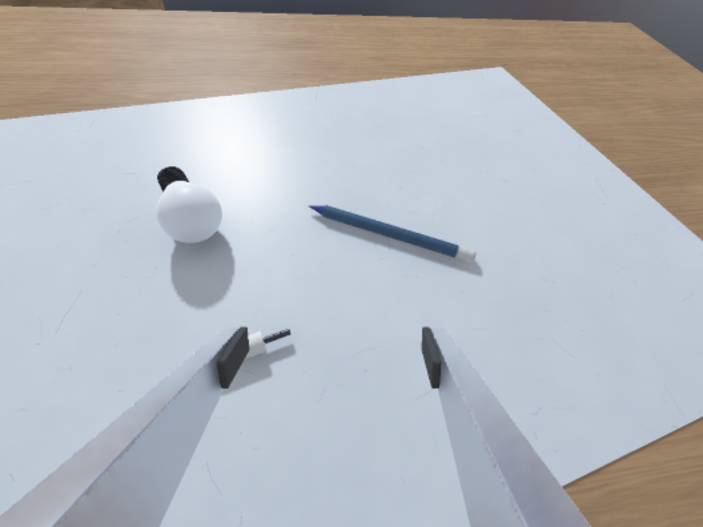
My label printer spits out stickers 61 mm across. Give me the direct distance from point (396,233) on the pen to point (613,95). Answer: 330 mm
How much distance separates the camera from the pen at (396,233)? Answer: 231 mm
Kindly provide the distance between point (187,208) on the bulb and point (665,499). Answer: 269 mm
